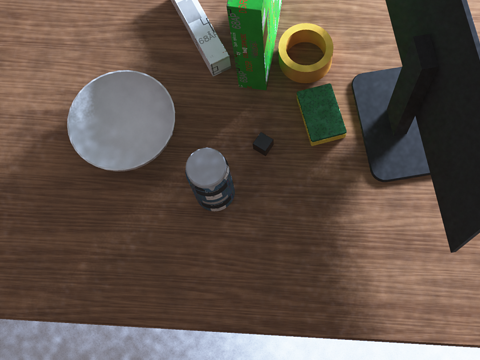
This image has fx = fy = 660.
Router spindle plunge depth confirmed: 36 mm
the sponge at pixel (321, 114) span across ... 69 mm.
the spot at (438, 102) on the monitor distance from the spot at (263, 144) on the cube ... 339 mm.
